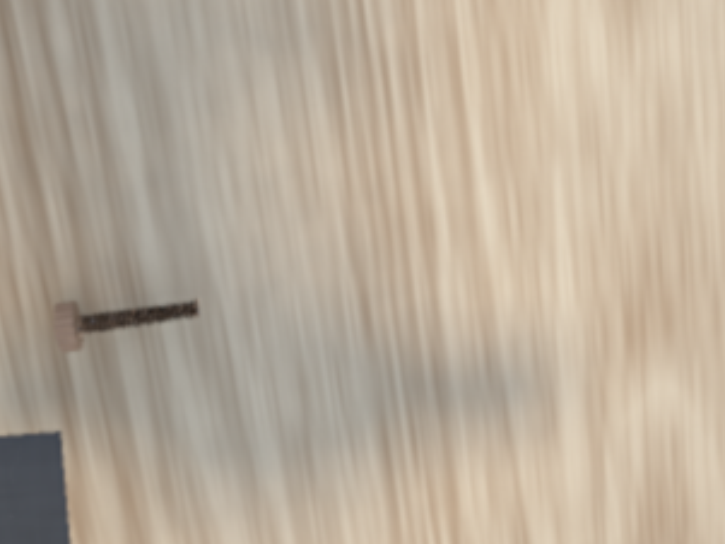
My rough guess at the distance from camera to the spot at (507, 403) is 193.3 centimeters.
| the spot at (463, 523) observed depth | 26.1 centimeters |
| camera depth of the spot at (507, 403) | 25.6 centimeters |
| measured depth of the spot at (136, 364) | 22.7 centimeters |
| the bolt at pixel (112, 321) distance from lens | 21.3 centimeters |
